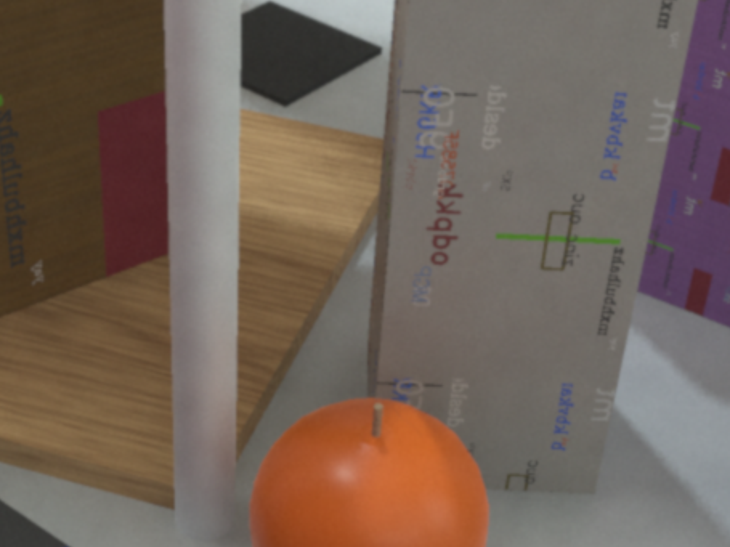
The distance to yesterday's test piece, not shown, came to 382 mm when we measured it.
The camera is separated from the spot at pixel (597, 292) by 434 mm.
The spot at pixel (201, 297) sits 401 mm from the camera.
